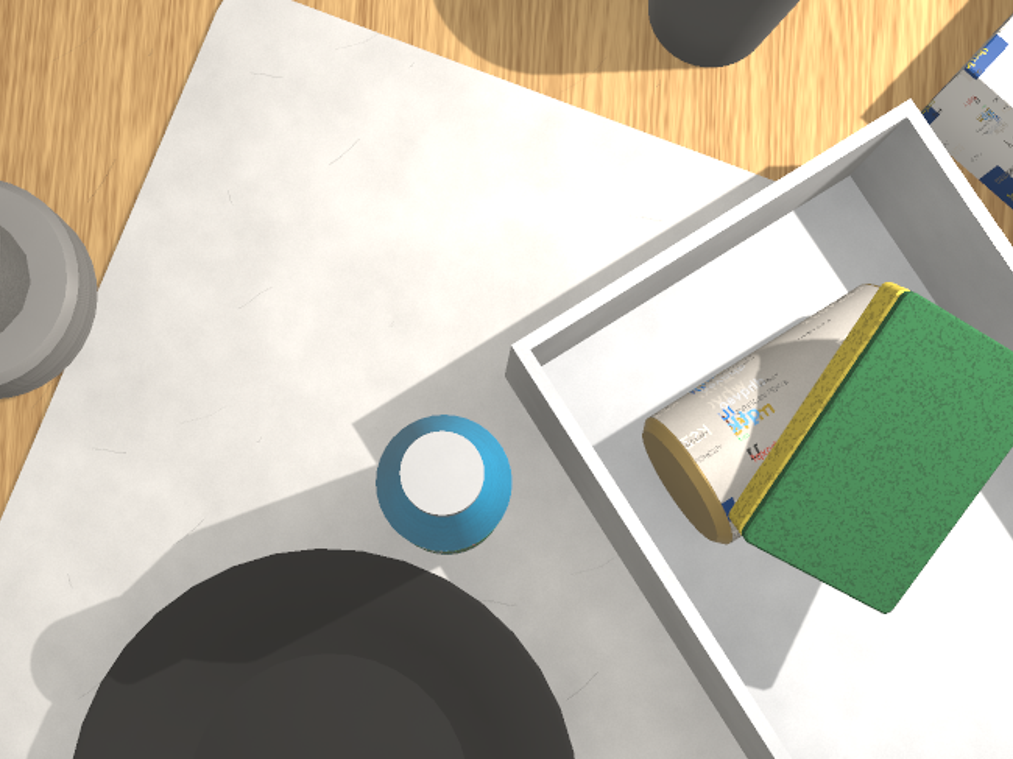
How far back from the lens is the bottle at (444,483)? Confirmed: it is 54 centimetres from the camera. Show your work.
Depth ≈ 54.0 cm (as stated)
Answer: 54.0 cm
